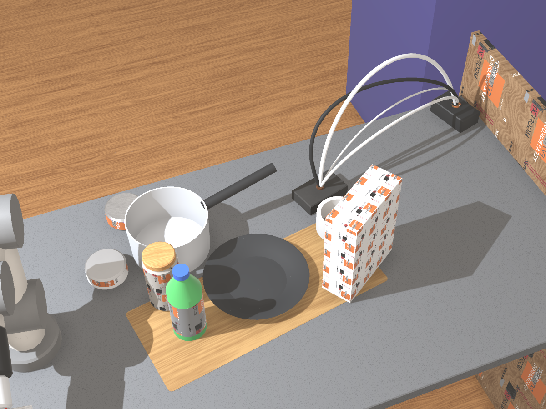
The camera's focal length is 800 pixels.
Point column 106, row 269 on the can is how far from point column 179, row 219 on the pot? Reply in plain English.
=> It comes to 0.21 m.
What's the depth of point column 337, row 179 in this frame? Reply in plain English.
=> Approximately 1.79 m.
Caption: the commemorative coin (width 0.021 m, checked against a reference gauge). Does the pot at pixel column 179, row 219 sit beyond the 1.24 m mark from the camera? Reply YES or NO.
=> YES
